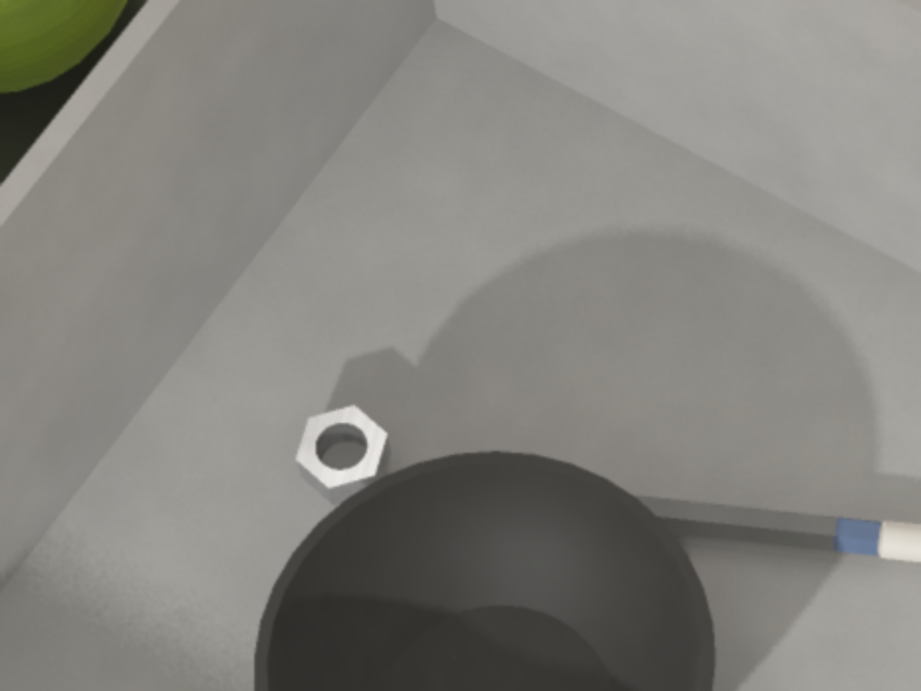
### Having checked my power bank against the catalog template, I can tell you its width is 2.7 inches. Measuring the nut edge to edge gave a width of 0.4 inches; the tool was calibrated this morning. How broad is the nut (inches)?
0.4

